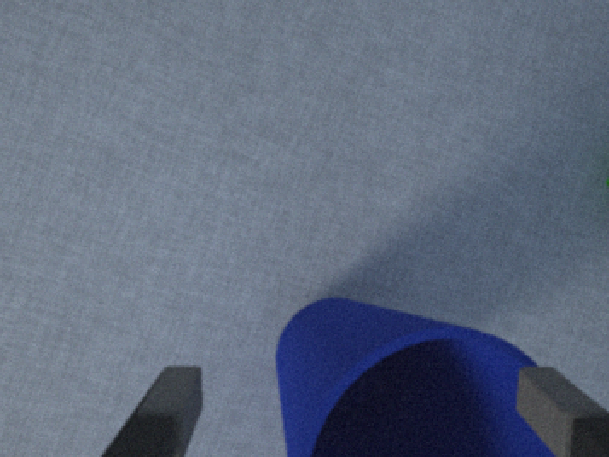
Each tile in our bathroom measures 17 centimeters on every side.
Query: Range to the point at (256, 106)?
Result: 22.1 centimeters
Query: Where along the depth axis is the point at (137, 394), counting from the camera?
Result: 21.5 centimeters
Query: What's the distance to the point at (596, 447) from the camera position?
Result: 9.7 centimeters
